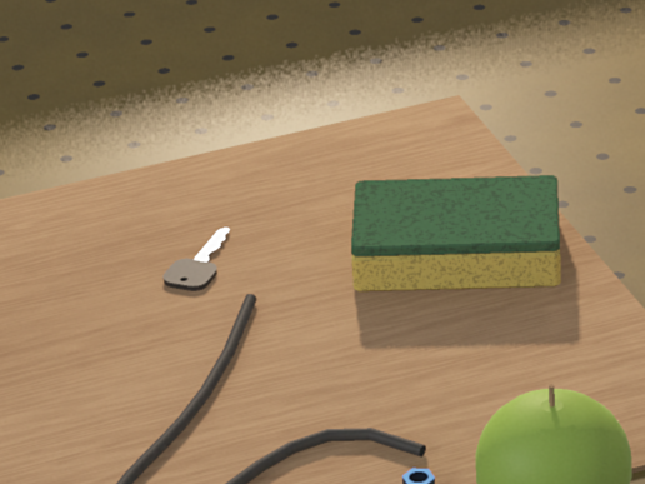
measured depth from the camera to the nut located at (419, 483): 1.5 m
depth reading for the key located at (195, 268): 1.6 m
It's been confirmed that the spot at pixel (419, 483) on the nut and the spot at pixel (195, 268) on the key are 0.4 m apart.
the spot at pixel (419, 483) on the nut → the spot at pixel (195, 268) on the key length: 0.4 m
